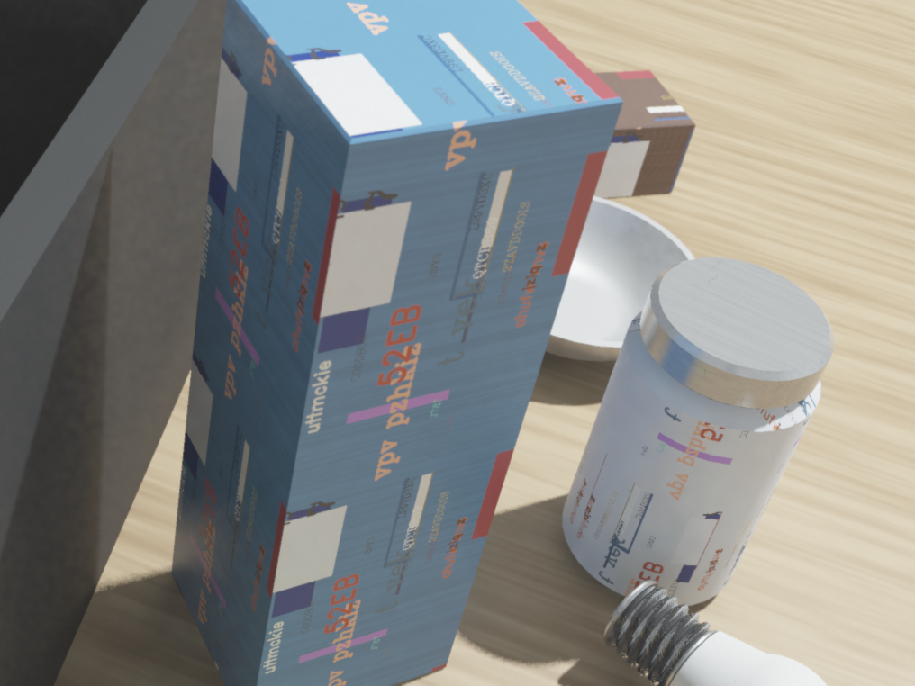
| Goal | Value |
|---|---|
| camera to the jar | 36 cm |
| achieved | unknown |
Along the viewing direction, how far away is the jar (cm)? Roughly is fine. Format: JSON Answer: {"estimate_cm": 42}
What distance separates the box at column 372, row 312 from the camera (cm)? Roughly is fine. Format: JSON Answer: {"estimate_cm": 32}
